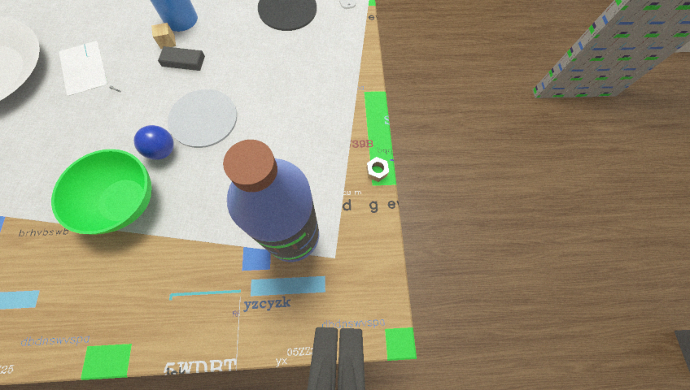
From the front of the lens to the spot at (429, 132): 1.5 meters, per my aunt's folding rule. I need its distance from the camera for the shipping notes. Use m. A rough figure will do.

1.5

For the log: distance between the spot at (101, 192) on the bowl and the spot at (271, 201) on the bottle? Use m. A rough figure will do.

0.38

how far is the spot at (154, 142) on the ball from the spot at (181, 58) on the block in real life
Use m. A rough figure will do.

0.19

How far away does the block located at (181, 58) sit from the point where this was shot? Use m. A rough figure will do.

0.55

